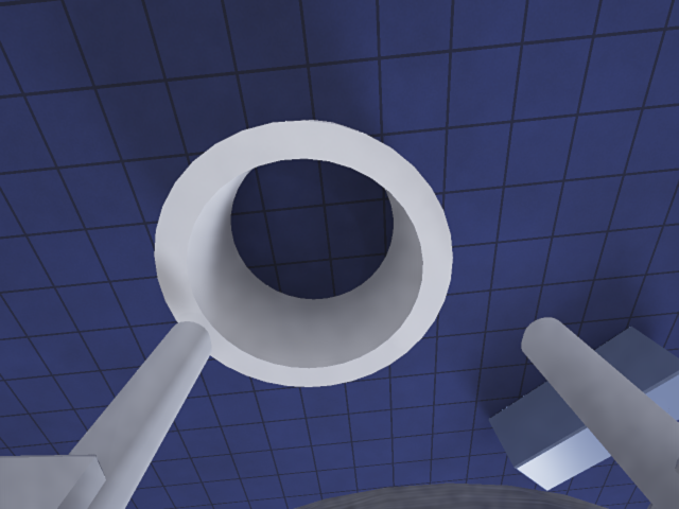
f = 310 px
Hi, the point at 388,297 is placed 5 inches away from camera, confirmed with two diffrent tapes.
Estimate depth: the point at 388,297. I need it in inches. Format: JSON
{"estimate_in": 5}
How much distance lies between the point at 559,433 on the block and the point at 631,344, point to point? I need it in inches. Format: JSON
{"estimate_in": 2.5}
